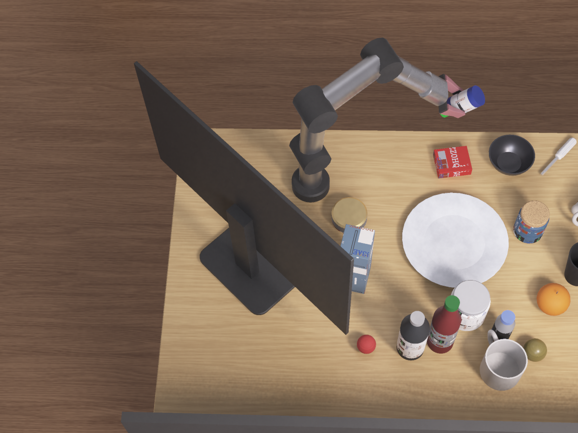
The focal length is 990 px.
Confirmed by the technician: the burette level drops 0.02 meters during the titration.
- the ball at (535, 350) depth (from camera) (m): 2.15
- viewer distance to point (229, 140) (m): 2.47
